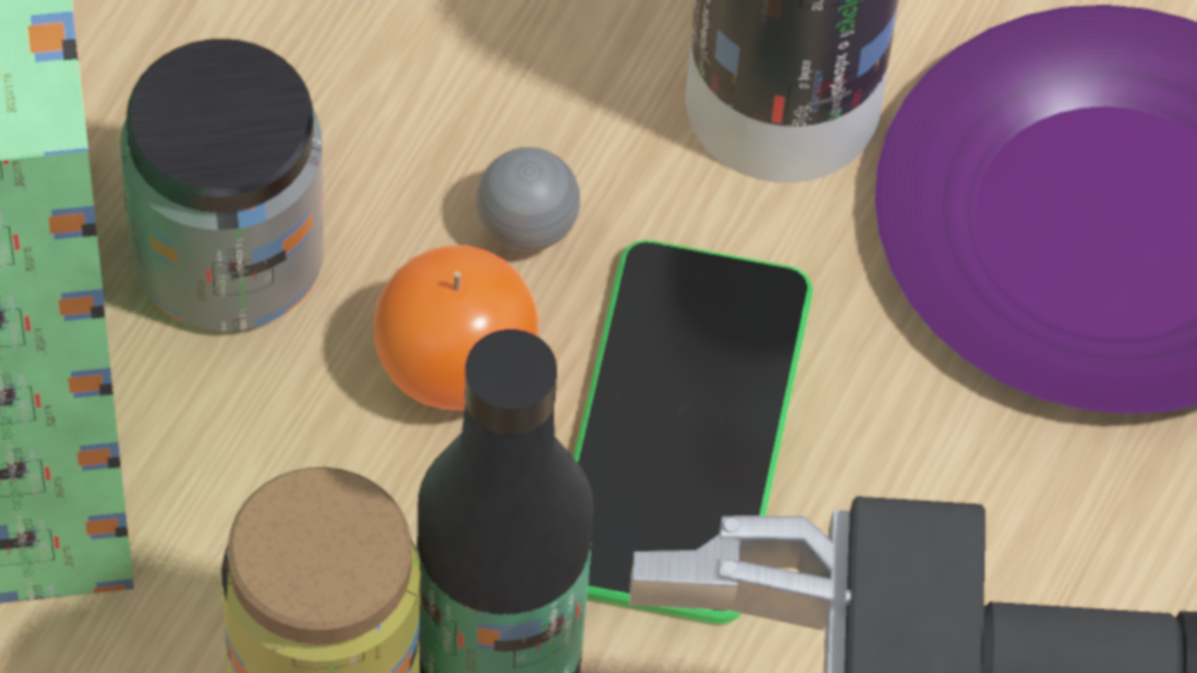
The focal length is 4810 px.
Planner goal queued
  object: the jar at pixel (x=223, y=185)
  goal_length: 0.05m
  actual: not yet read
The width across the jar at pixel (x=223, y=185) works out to 0.07m.
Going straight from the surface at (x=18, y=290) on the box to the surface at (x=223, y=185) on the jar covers 0.18m.
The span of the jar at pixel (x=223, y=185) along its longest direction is 0.11m.
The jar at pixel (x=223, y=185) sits 1.74m from the camera.
